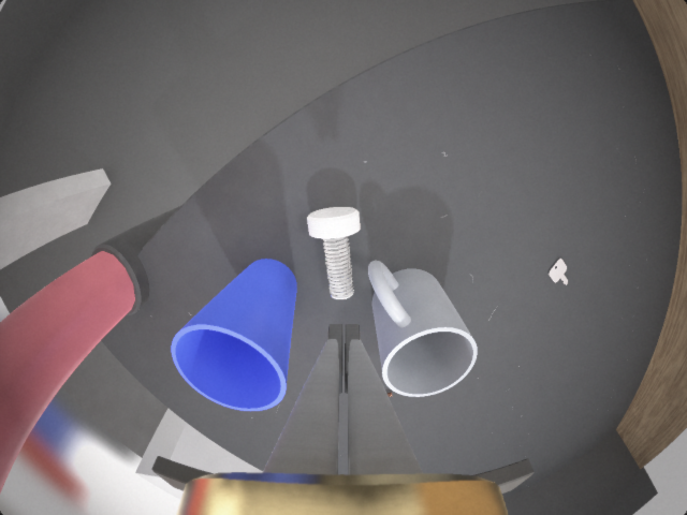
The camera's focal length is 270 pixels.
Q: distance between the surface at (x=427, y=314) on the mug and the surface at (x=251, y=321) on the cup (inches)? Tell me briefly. ~4.3 inches
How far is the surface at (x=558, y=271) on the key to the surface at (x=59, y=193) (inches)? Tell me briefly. It comes to 57.8 inches.
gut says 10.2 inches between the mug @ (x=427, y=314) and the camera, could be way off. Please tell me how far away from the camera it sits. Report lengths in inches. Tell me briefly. The depth is 6.4 inches.
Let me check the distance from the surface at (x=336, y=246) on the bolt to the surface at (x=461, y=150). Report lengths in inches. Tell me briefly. ~5 inches
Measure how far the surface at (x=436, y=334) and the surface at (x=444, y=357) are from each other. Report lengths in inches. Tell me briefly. ~1.2 inches
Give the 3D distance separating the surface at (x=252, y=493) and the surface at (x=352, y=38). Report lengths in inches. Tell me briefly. About 42.6 inches, straight-line.
